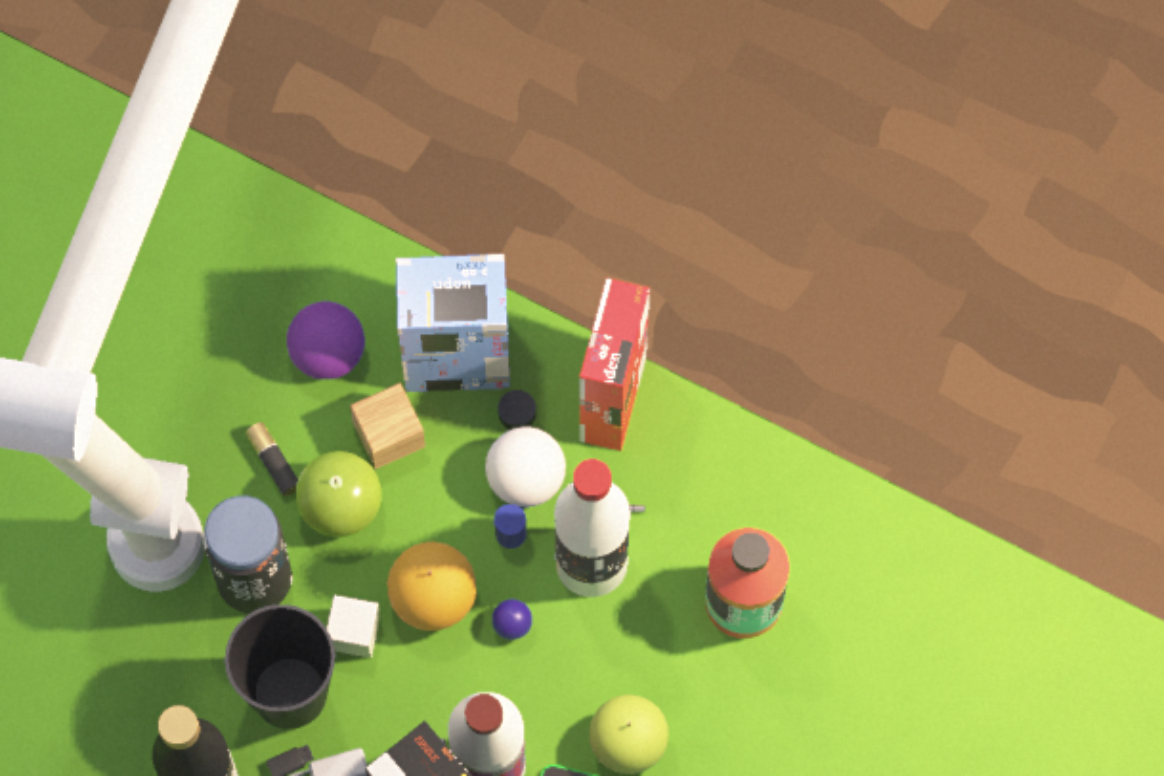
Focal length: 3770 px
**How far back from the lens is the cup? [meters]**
3.14

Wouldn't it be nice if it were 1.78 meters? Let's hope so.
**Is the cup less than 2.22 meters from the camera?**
Nope

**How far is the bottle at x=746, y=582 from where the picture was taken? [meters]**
3.02

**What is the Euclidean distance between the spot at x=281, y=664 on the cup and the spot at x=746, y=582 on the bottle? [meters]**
0.4

